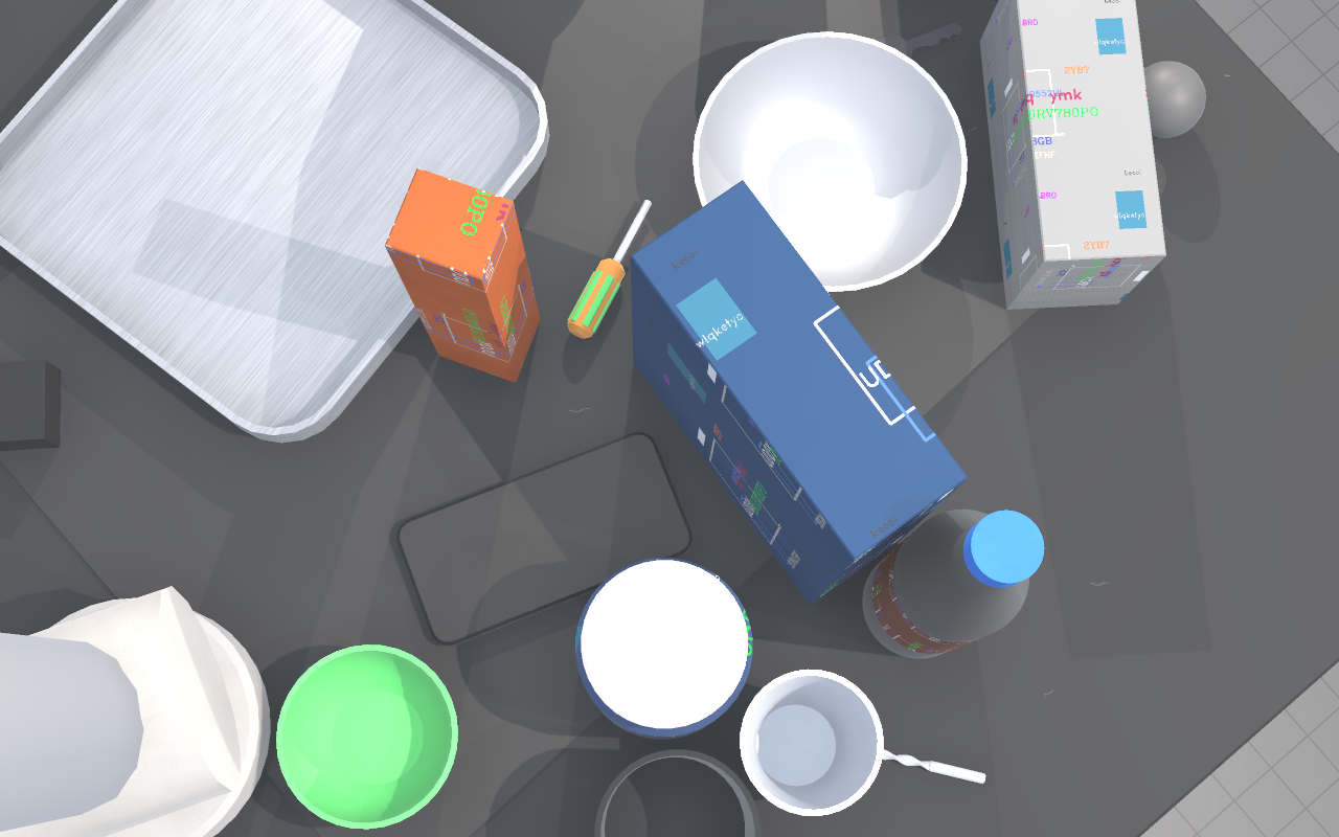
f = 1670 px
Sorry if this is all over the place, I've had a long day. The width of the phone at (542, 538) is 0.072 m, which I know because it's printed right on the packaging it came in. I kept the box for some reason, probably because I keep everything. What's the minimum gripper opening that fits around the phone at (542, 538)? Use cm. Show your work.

True span: about 7.2 cm (as stated)
There's nothing to calculate: the width is 7.2 cm.
